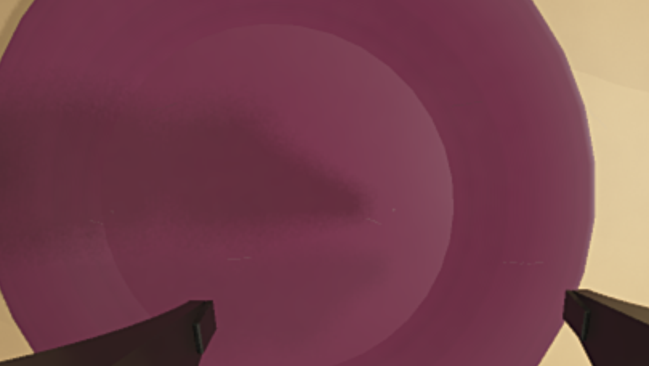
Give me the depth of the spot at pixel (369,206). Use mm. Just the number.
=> 200
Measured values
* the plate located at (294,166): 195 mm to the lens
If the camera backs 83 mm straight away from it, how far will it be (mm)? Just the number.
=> 278
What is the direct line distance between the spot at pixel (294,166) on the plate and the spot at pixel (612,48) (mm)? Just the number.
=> 134
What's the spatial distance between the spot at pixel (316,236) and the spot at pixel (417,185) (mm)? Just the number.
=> 43
